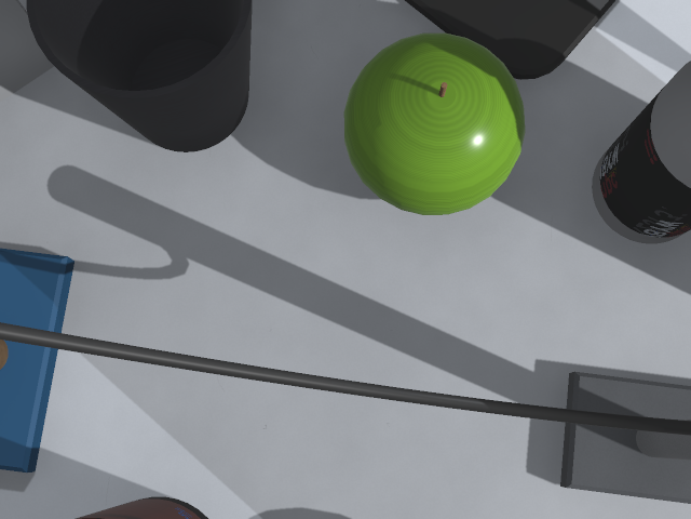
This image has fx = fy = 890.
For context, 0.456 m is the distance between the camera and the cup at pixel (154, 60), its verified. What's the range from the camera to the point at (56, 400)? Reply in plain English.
It's 0.427 m away.
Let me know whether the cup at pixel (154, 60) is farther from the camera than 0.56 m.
no
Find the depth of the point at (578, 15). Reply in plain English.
The camera is 0.453 m from the point at (578, 15).
